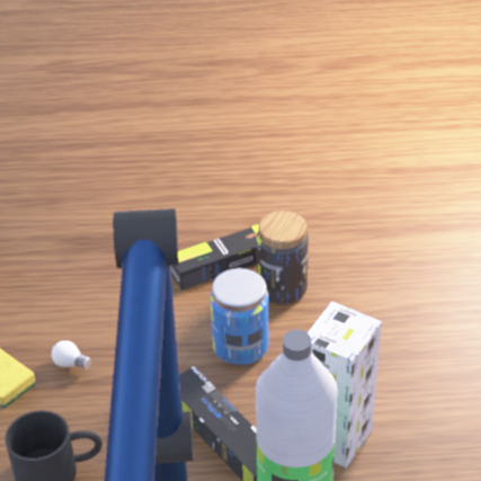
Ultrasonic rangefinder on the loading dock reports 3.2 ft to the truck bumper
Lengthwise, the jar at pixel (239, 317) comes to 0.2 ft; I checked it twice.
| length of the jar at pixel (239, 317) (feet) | 0.2 |
